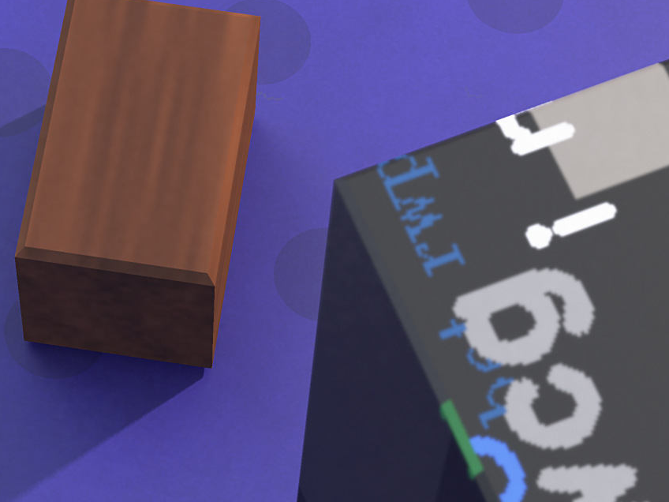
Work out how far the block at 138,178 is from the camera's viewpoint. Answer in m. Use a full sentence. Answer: The block at 138,178 has a depth from the camera of 0.472 m.
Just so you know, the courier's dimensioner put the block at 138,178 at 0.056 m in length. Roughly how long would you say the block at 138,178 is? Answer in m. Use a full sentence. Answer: The overall length of the block at 138,178 works out to 0.056 m.
